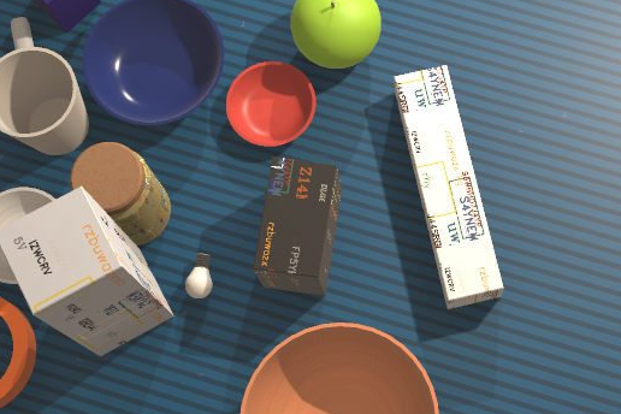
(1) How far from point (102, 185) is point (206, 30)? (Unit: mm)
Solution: 199 millimeters.
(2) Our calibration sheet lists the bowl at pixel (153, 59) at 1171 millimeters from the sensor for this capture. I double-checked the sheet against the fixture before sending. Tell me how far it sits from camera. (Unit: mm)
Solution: 1171 millimeters.
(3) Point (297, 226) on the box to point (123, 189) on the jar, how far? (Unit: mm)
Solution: 139 millimeters.
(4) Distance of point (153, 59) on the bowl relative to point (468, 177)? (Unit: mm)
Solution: 304 millimeters.
